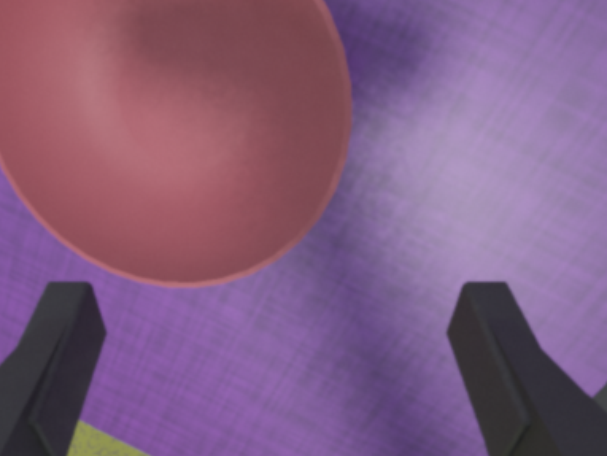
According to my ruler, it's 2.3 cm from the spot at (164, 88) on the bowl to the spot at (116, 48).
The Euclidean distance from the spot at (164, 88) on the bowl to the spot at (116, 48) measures 2.3 cm.
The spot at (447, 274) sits 20.3 cm from the camera.
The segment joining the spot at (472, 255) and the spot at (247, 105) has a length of 10.5 cm.
